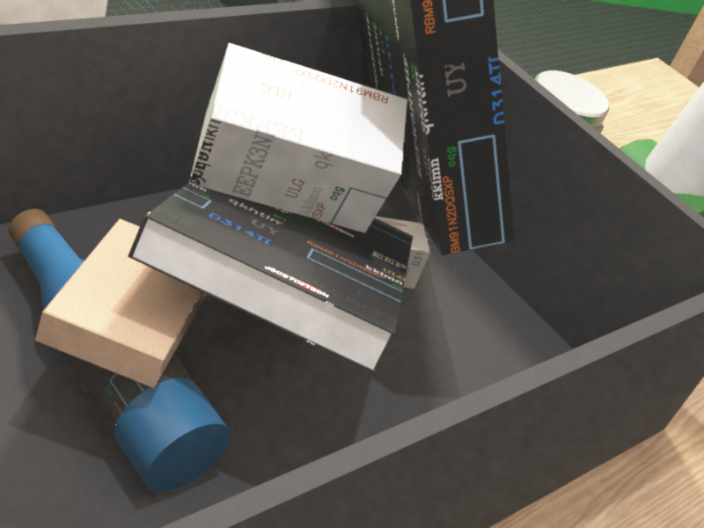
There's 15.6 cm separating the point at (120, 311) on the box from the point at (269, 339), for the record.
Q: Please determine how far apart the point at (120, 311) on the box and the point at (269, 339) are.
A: 15.6 cm
